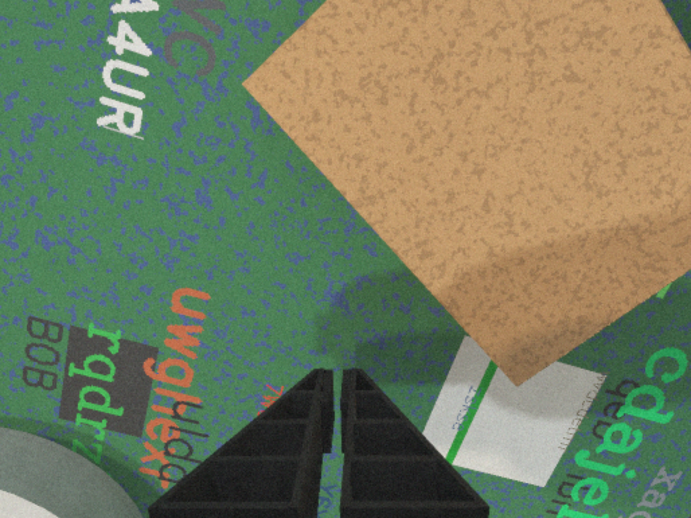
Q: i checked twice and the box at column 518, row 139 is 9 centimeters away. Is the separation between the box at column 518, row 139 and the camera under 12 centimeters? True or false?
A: true
